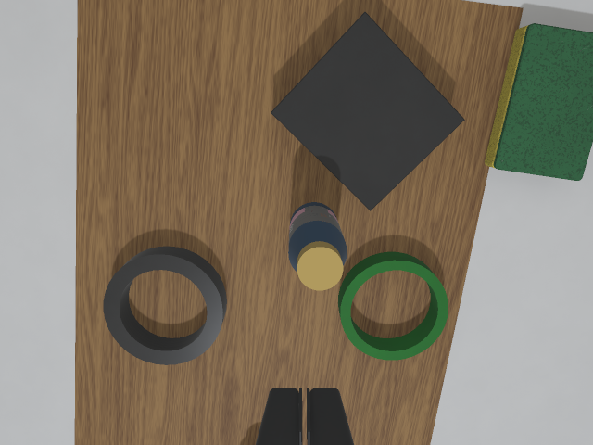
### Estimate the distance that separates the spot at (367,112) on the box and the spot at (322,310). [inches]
7.3 in

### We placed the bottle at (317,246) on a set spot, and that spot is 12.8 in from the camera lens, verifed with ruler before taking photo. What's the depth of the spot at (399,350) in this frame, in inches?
17.6 in

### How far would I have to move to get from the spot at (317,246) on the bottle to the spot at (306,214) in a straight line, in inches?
2.9 in

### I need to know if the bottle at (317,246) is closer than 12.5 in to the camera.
no

